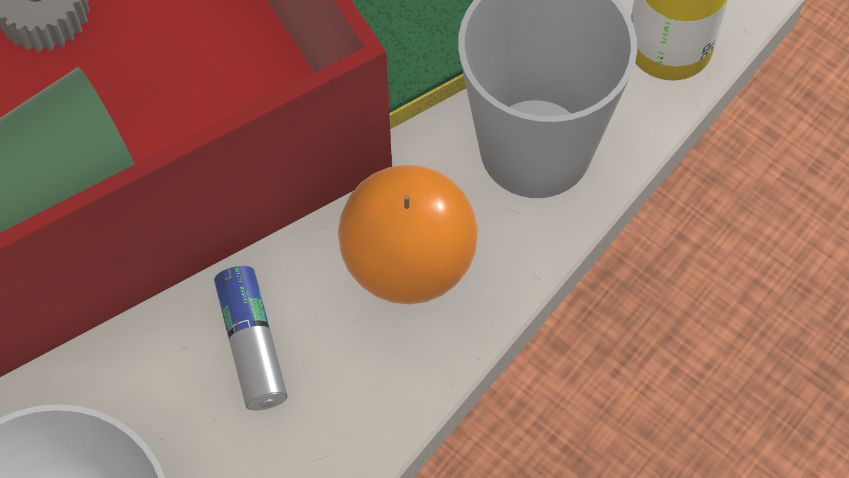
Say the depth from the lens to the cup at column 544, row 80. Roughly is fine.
90 centimetres
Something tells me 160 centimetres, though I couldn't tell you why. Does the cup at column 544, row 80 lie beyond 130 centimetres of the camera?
no
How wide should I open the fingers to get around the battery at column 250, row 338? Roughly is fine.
2 centimetres
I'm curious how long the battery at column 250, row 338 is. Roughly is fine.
7 centimetres
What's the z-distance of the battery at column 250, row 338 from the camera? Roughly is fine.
84 centimetres
